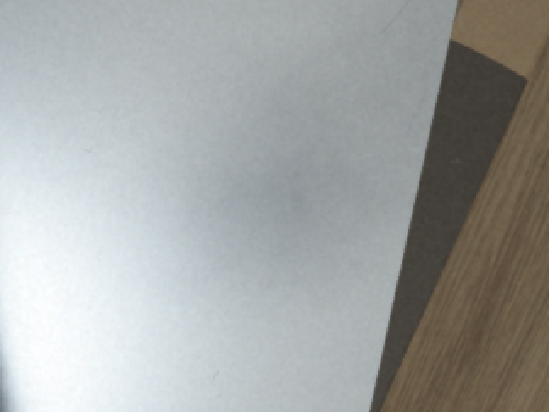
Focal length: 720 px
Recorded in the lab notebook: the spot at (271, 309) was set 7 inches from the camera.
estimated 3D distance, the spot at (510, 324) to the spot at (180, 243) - 25 inches
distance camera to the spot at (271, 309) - 7 inches
